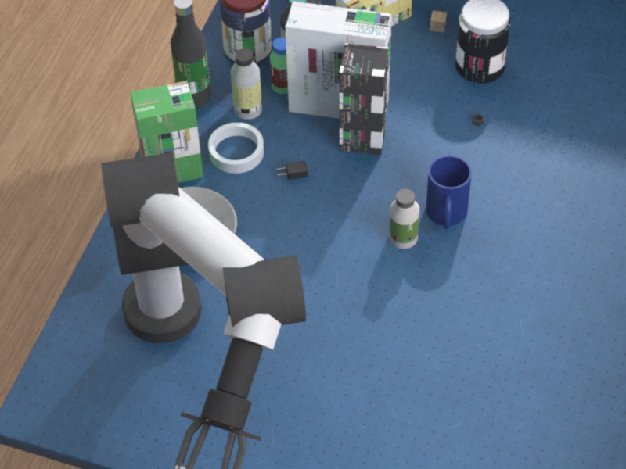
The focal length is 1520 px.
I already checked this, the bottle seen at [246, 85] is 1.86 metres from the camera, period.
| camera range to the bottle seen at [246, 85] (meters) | 1.86 |
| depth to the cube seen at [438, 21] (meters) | 1.98 |
